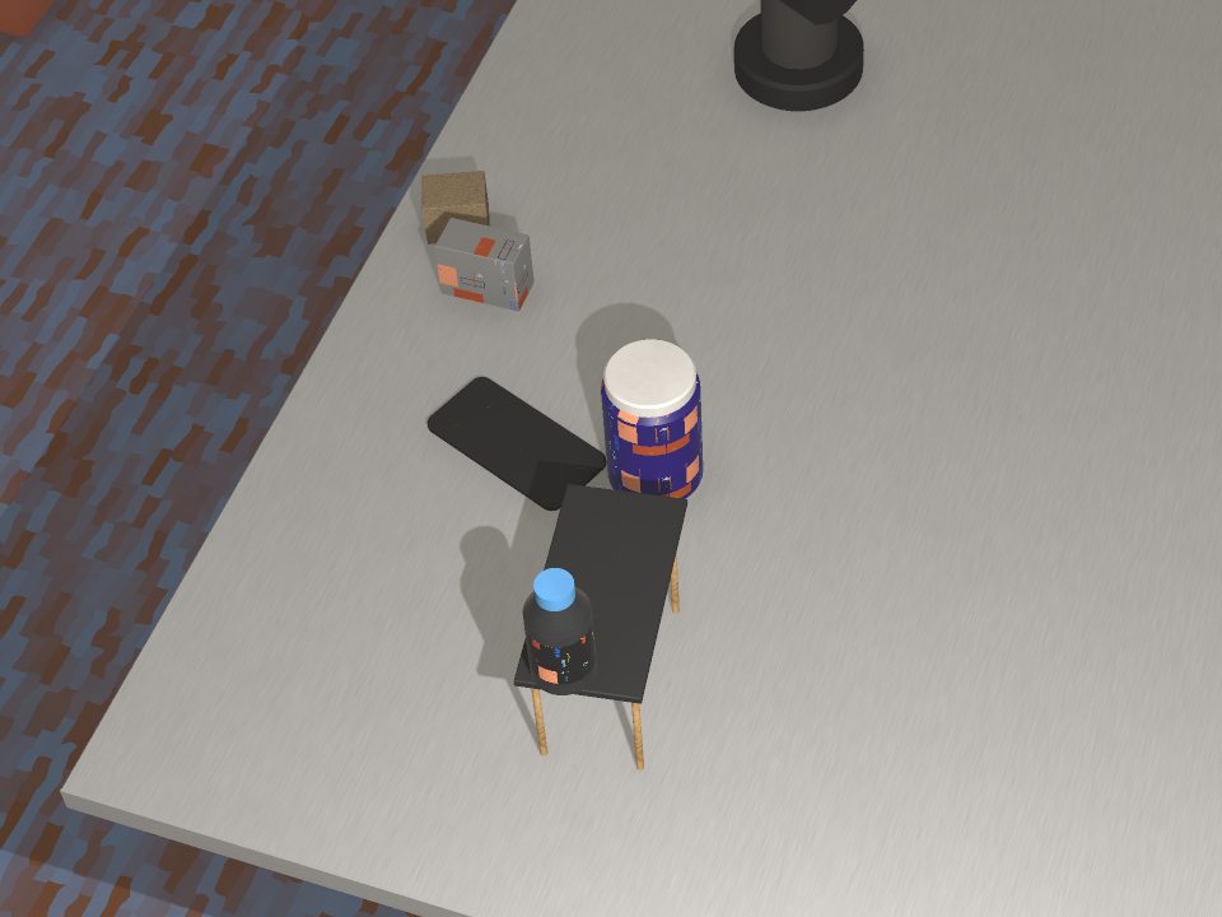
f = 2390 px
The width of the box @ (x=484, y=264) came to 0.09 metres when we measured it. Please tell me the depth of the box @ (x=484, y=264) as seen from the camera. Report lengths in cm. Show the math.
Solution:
Actual size = 9.0 cm (given)
Edge pixels: (435, 252), (532, 275)
Size in the image = √((532 - 435)² + (275 - 252)²) = 100 px
Depth = focal length · actual size / size in the image = 2390 · 9.0 / 100 = 215.1 cm
